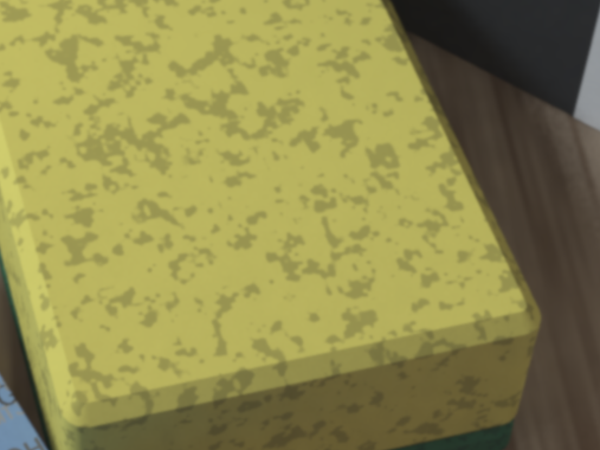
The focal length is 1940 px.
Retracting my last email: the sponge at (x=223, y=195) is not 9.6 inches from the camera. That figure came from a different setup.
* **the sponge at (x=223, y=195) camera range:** 9.7 inches
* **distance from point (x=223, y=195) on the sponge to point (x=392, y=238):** 0.9 inches
